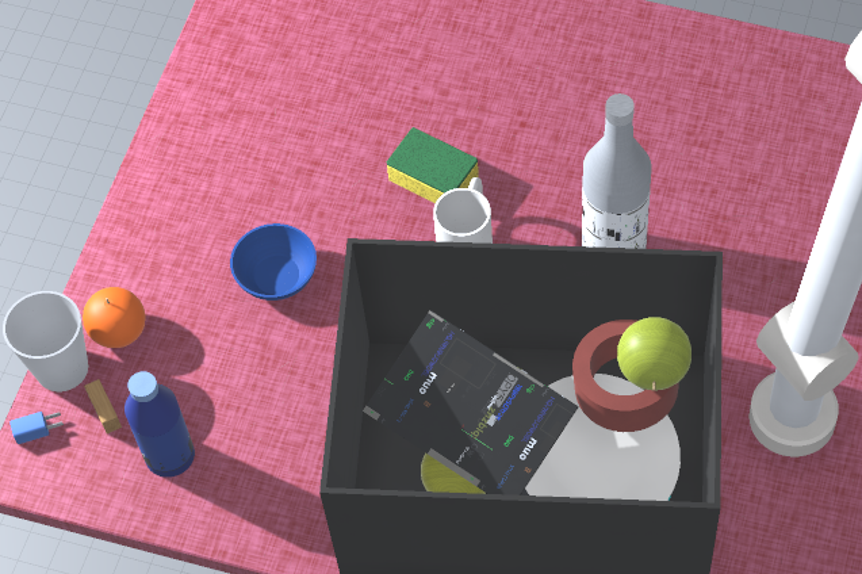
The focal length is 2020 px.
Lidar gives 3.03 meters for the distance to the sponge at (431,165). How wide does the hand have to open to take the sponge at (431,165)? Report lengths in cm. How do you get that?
Distance from the camera: about 303.0 cm (given)
Edges: (419, 195), (445, 144)
Size in pixels = sqrt((445 - 419)^2 + (195 - 144)^2) = 57 px
True size = distance from the camera * size in pixels / focal length = 303.0 * 57 / 2020 = 8.6 cm
